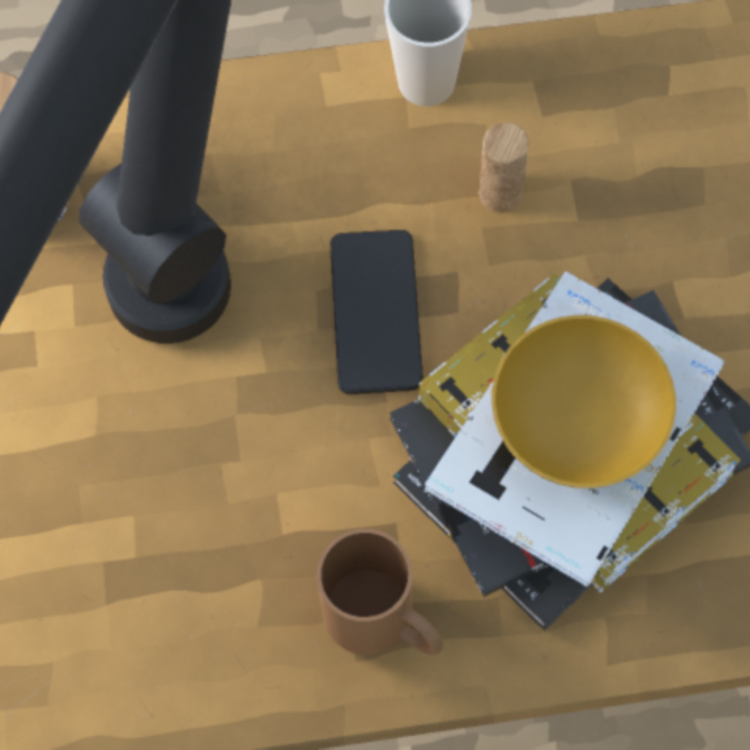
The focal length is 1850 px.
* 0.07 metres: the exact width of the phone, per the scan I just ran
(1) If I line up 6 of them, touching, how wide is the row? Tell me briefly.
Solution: That would be 0.42 metres.
